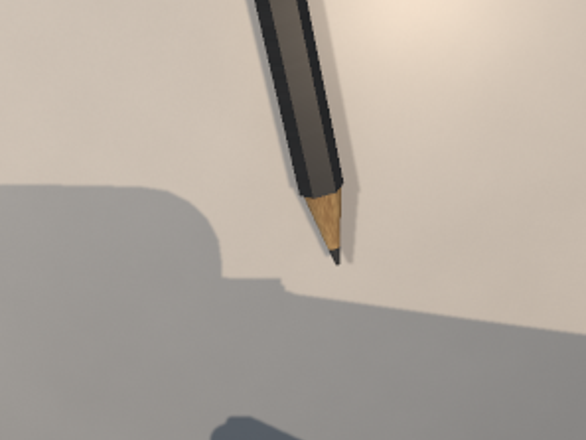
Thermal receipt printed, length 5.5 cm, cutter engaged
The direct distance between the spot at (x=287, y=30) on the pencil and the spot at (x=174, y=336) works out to 8.5 cm.
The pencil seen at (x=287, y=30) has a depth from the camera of 17.2 cm.
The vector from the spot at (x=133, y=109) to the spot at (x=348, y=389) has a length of 9.9 cm.
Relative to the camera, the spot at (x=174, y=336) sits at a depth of 20.6 cm.
